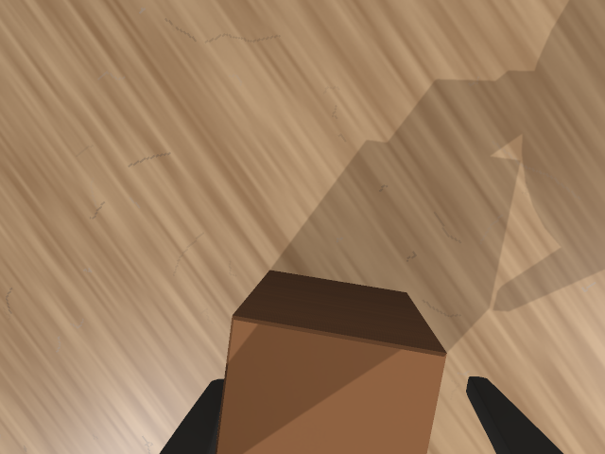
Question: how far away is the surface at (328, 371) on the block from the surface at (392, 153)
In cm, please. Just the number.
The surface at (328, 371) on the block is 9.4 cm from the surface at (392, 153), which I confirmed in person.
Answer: 9.4

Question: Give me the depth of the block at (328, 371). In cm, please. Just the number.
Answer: 10.4

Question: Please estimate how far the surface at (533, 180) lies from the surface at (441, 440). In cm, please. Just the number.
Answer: 12.2

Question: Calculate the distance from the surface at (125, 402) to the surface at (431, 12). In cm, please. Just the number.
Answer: 22.5

